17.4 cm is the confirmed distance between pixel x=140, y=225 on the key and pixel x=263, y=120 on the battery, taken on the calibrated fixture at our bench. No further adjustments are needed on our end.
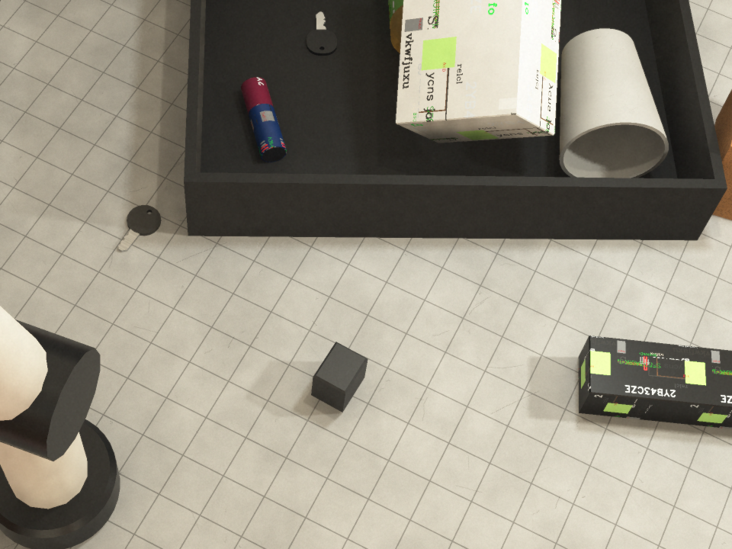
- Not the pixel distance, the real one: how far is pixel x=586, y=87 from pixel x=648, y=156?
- 10.8 cm.
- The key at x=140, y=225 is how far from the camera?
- 135.3 cm.
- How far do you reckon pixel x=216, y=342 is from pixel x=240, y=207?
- 13.8 cm.
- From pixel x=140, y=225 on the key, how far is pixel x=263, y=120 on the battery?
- 17.4 cm.
